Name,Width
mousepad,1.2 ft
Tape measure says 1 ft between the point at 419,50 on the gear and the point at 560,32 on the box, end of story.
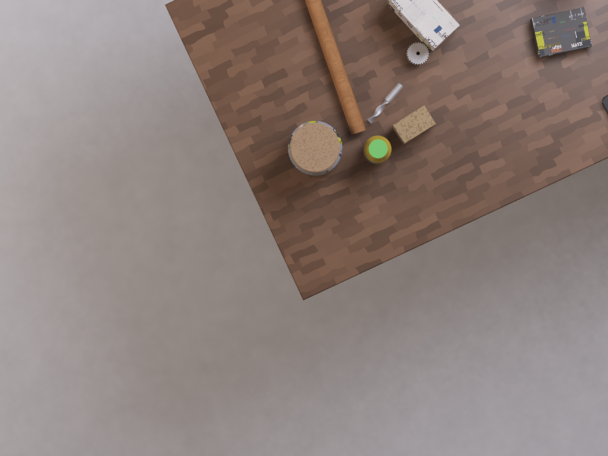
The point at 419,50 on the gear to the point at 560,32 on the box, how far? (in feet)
1 ft.
